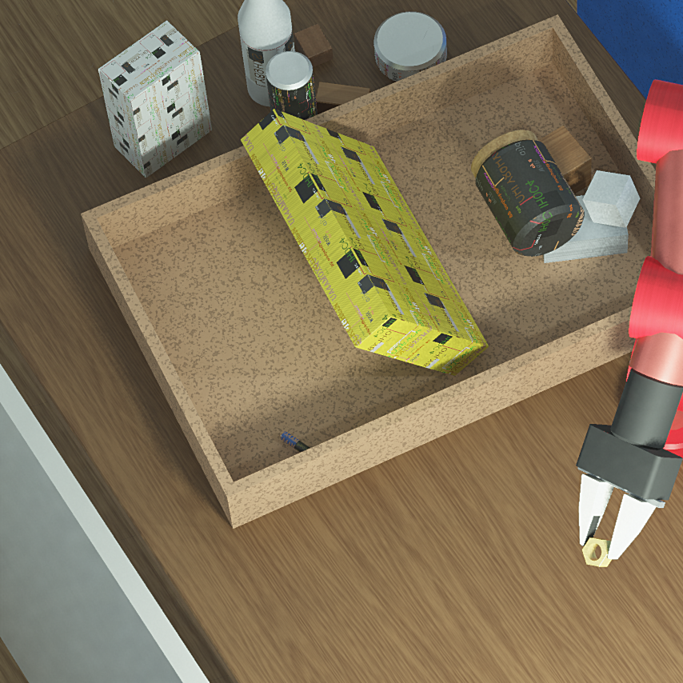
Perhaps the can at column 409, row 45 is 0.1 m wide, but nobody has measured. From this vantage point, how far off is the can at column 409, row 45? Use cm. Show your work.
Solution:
Physical size ≈ 8.6 cm
Edge pixels: (375, 56), (442, 28)
Size in the image = √((442 - 375)² + (56 - 28)²) = 73 px
Focal length ≈ 3260 px
Distance = focal length · physical size / size in the image = 3260 · 8.6 / 73 = 384.1 cm
